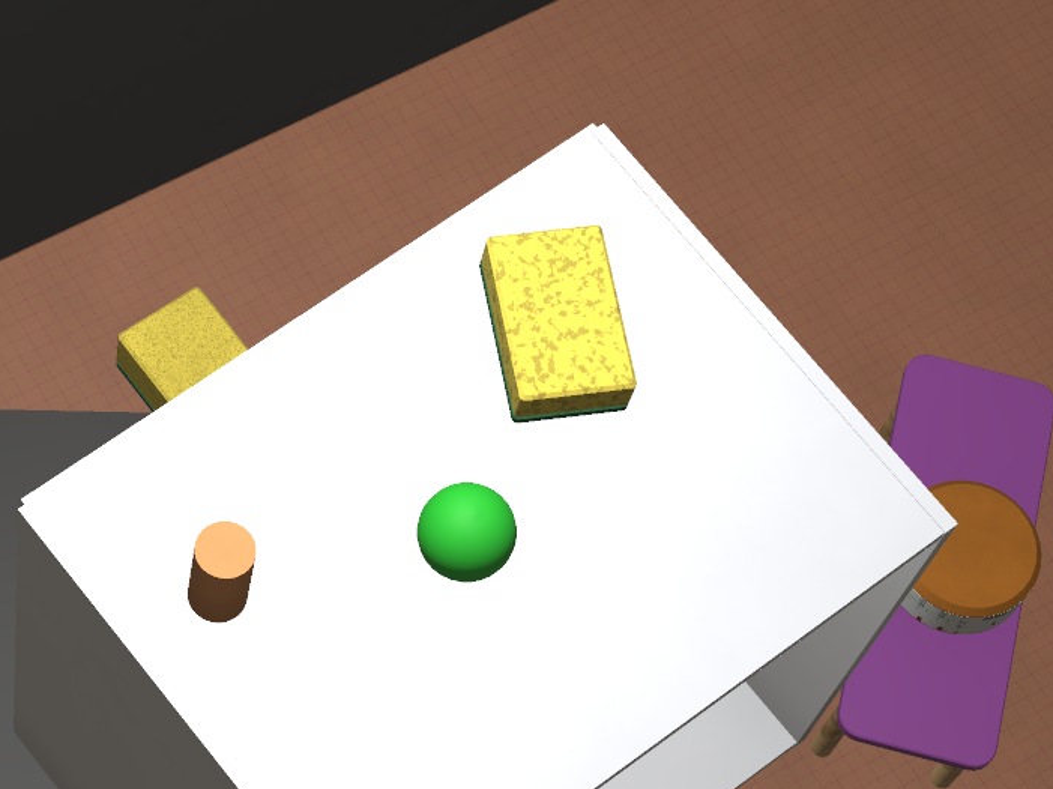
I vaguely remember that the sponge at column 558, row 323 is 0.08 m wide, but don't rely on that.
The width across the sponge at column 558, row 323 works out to 0.06 m.
